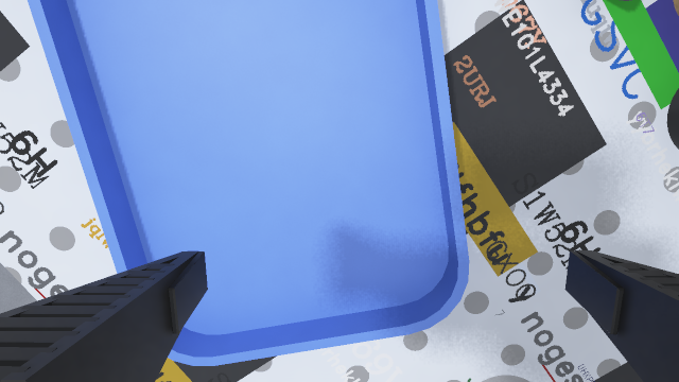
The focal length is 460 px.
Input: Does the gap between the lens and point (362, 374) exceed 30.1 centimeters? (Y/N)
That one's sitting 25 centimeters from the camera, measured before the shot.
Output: N
